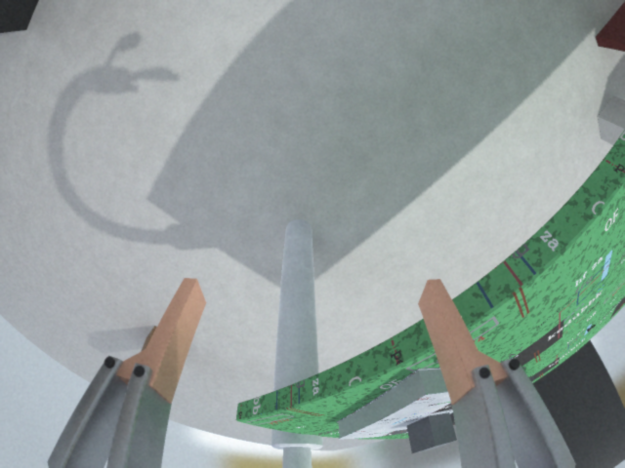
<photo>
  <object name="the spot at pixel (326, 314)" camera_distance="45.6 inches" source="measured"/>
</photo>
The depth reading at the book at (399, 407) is 7.2 inches.
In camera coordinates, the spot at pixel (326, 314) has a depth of 45.6 inches.
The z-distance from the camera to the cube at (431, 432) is 7.8 inches.
